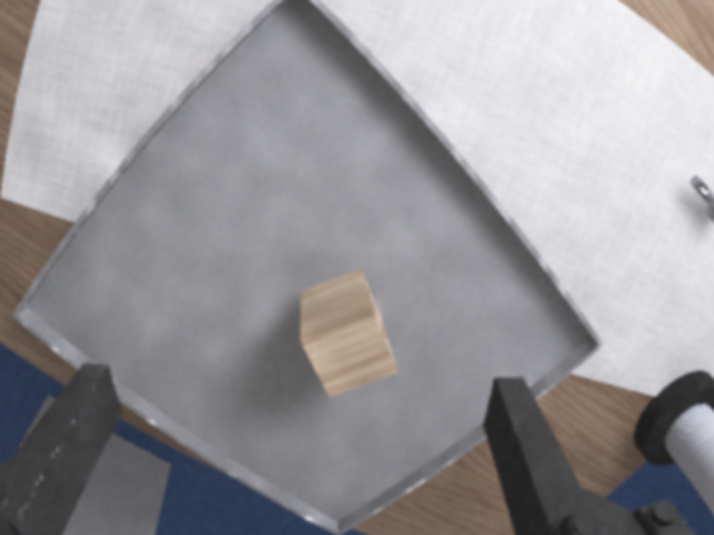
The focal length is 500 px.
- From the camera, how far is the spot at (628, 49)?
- The depth is 232 mm.
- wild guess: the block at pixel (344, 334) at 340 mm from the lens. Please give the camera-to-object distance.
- I'd say 223 mm.
